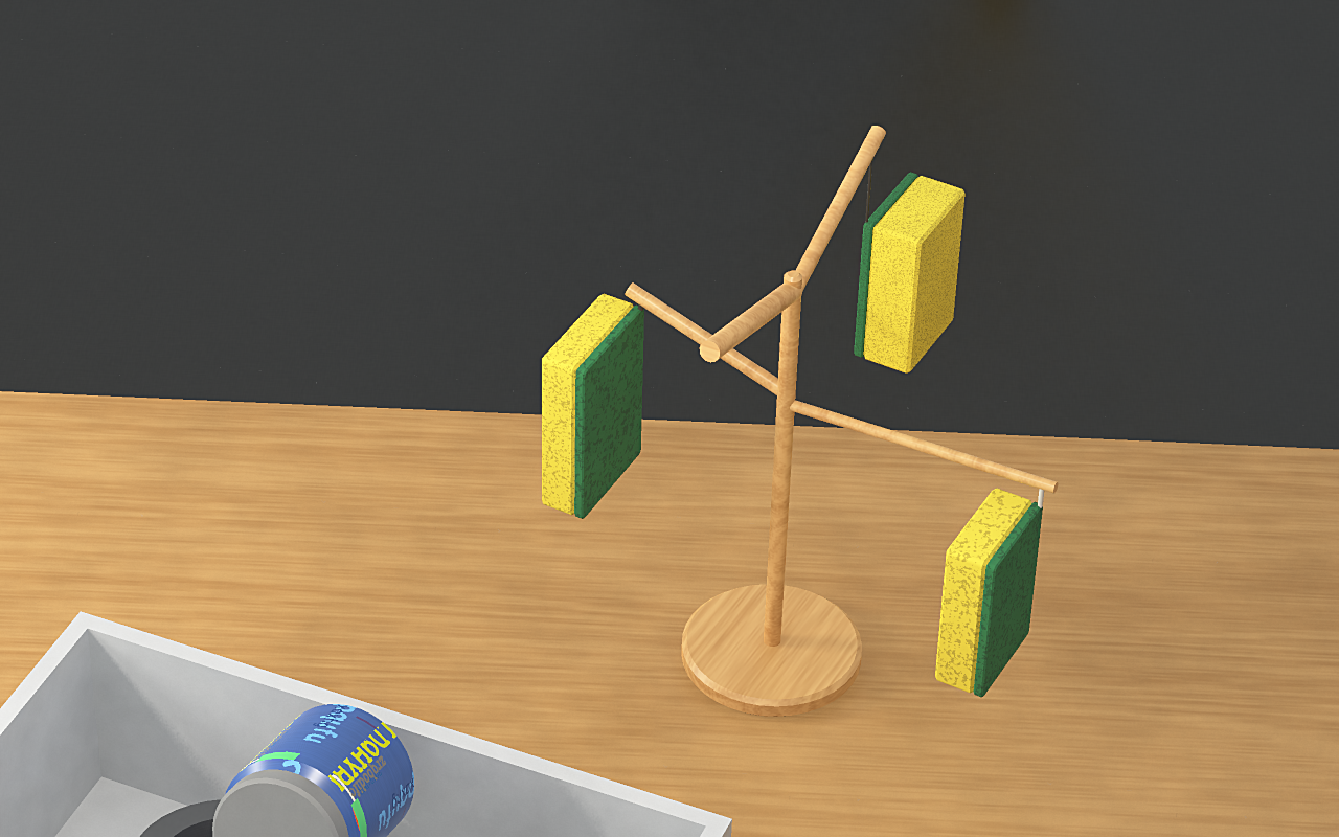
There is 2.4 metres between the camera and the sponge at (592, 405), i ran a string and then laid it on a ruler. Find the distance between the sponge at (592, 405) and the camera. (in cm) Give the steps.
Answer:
Distance from the camera = 240.0 cm (given)
No estimate is needed, so the answer is 240.0 cm.
